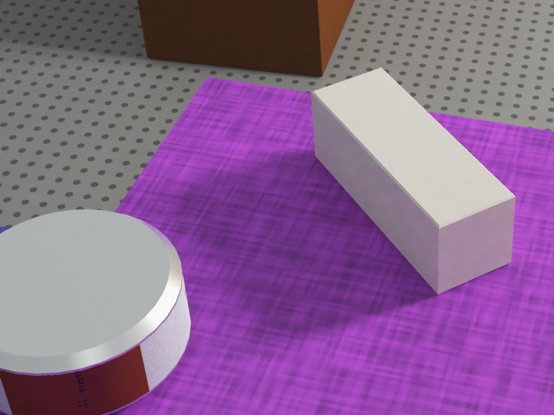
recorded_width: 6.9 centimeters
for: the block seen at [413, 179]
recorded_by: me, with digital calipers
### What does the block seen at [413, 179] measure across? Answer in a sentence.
For the block seen at [413, 179], the width is 6.9 centimeters.

